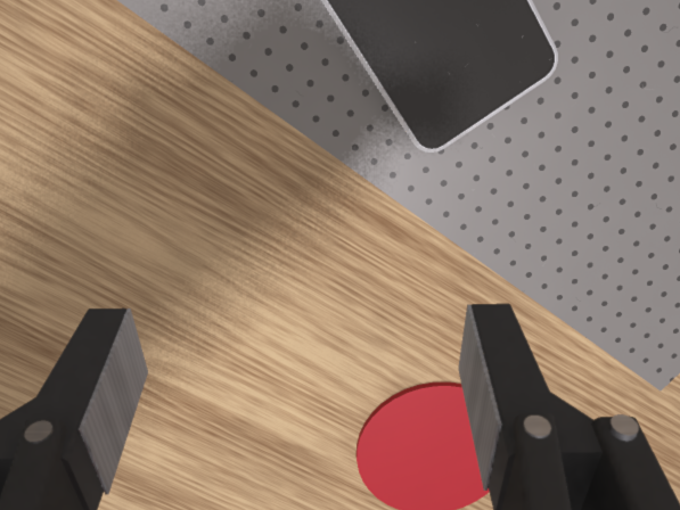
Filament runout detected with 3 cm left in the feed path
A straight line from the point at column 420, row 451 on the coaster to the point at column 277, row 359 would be 10 cm long.
